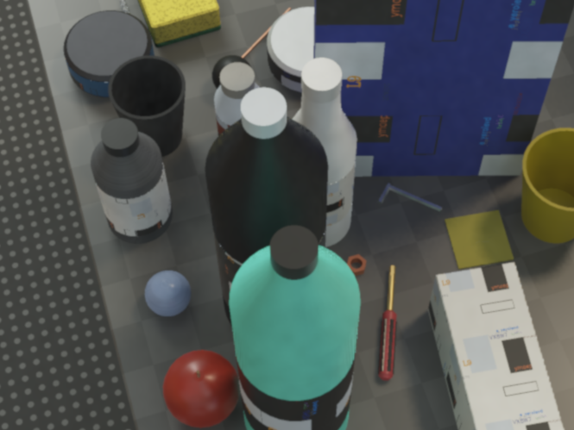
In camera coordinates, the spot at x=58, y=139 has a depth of 198.6 cm.
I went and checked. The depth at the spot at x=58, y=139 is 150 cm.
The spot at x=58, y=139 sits 150 cm from the camera.
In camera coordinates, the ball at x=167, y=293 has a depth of 76.5 cm.
